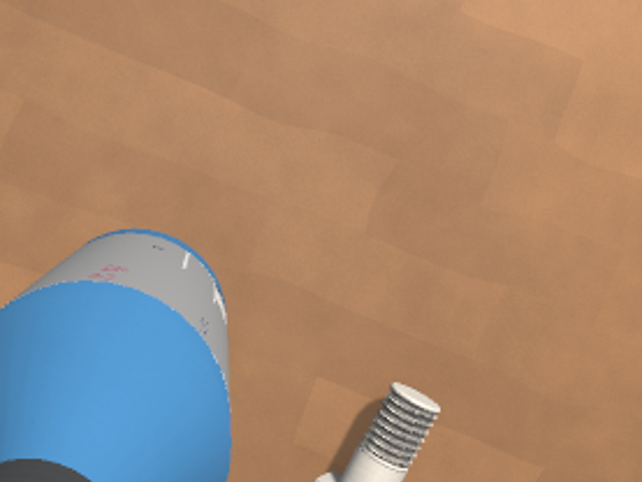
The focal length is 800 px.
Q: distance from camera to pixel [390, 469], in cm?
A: 28 centimeters
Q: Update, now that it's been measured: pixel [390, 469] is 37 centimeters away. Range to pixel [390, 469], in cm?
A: 37 centimeters
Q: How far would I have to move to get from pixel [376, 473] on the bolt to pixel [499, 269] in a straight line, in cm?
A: 11.5 centimeters
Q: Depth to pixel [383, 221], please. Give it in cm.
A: 38.9 centimeters
